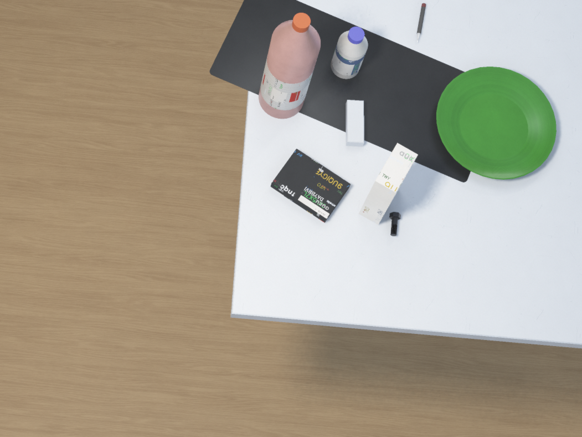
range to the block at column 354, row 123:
2.44 metres
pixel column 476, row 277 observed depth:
2.38 metres
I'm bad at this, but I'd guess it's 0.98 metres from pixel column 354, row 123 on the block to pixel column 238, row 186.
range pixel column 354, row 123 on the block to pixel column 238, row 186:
0.96 metres
